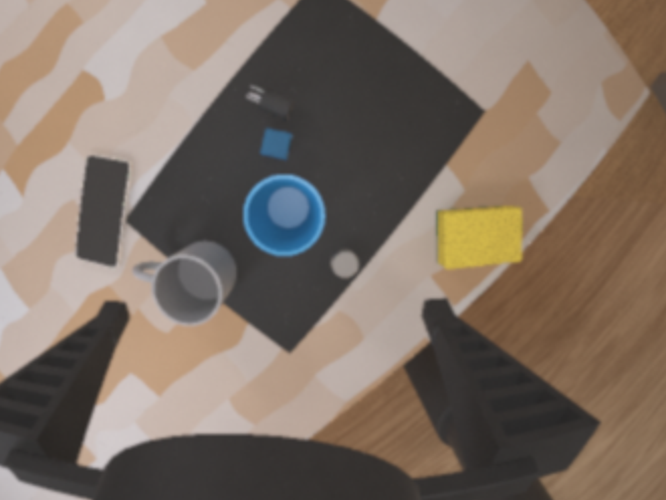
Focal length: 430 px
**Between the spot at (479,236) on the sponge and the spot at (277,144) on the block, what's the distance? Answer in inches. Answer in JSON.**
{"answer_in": 10.2}

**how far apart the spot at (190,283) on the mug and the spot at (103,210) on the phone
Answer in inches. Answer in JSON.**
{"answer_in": 5.7}

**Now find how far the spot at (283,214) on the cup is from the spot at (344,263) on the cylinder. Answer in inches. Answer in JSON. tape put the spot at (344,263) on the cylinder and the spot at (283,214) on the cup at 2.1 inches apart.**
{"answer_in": 2.1}

